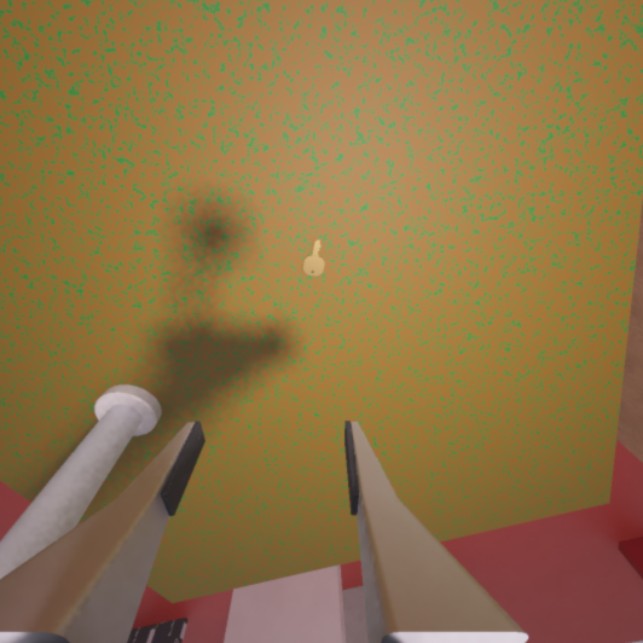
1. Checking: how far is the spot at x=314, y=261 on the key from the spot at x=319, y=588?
approx 213.3 cm
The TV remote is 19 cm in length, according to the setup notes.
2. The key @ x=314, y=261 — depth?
Depth: 36.5 cm.
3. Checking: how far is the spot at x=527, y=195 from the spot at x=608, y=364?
My estimate is 31.8 cm.
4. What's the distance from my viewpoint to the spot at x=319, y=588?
Somewhere near 174.1 cm.
